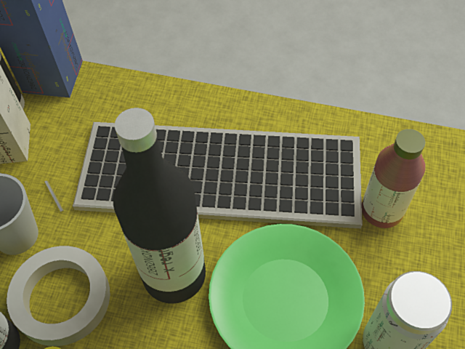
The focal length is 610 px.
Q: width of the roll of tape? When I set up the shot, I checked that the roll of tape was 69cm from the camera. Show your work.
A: Depth = 69.0 cm (given)
Edges: (22, 332), (95, 259)
Size in the image = sqrt((95 - 22)^2 + (332 - 259)^2) = 103 px
Physical size = depth * size in the image / focal length = 69.0 * 103 / 610 = 11.7 cm
